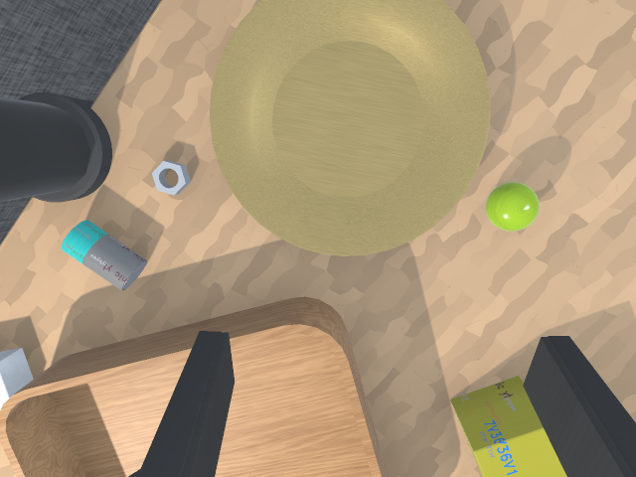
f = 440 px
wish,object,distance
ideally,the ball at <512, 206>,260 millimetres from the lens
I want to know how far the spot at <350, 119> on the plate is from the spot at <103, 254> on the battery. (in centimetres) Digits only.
23.5
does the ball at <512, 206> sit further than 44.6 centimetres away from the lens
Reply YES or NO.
NO
